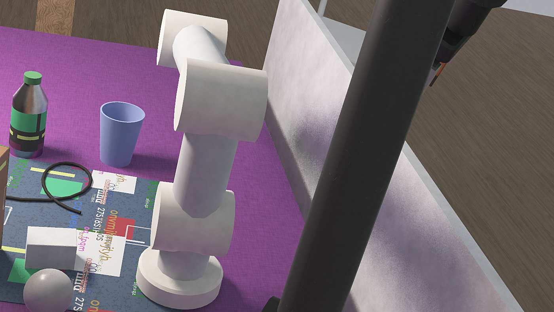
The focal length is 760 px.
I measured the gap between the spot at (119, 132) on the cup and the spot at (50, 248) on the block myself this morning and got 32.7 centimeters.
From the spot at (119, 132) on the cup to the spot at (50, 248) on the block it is 32.7 centimeters.
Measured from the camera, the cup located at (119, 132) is 139 centimeters away.
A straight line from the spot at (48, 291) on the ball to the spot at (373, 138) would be 53 centimeters long.
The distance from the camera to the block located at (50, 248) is 112 centimeters.
